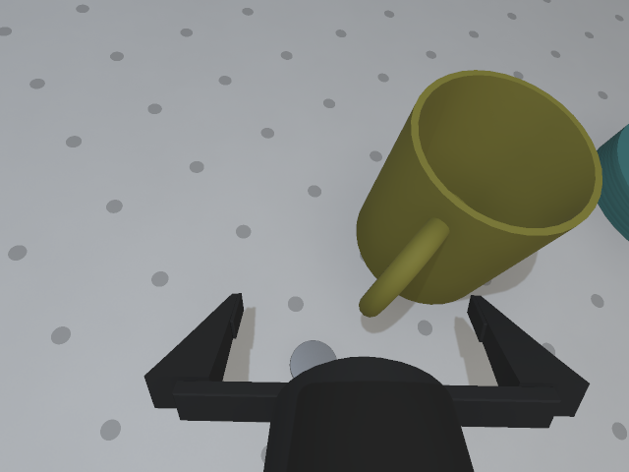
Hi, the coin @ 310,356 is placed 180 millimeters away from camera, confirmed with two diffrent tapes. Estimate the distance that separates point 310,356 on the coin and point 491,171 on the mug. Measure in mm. 122 millimeters
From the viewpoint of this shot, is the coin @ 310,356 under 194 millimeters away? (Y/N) Y
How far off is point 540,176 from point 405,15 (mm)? 175 millimeters
